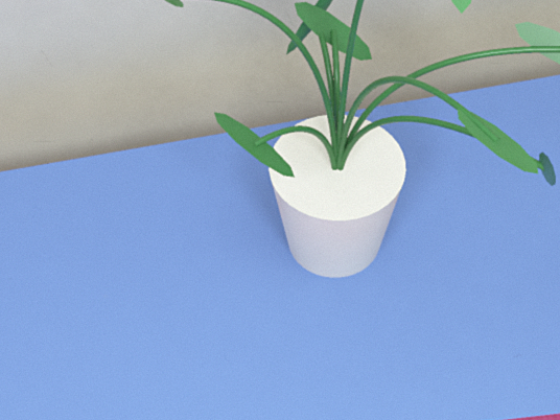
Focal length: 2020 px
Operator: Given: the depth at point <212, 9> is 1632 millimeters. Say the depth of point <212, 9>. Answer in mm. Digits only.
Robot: 1632
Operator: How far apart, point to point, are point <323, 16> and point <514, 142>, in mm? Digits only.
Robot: 248
